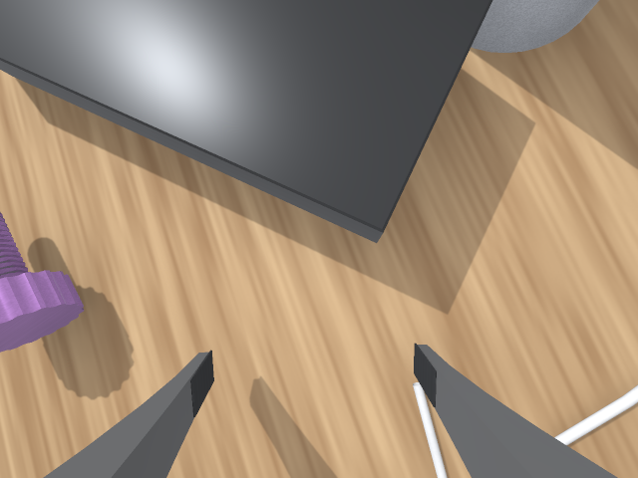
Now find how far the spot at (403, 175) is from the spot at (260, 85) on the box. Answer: 54 millimetres
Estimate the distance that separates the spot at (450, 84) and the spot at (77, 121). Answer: 170 millimetres
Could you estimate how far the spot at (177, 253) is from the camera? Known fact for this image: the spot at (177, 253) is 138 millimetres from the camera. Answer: 138 millimetres
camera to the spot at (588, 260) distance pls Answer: 116 millimetres
